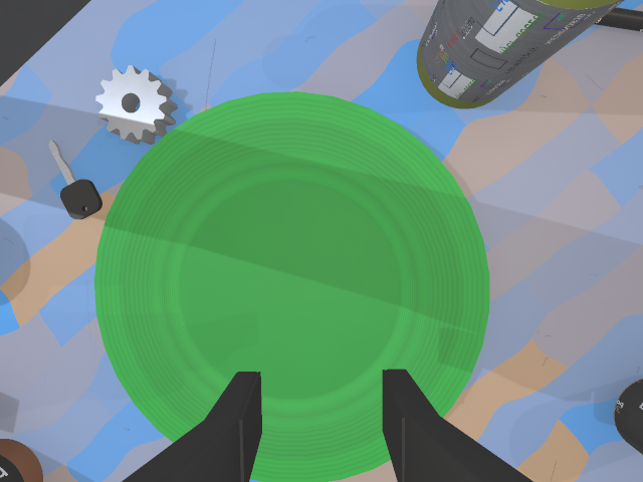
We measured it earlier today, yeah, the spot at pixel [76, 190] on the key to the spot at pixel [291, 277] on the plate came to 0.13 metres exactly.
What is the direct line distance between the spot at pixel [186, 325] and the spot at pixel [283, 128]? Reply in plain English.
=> The straight-line distance between the spot at pixel [186, 325] and the spot at pixel [283, 128] is 0.122 metres.
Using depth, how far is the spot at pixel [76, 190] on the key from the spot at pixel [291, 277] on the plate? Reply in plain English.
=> As the crow flies, the spot at pixel [76, 190] on the key to the spot at pixel [291, 277] on the plate is 0.13 metres.
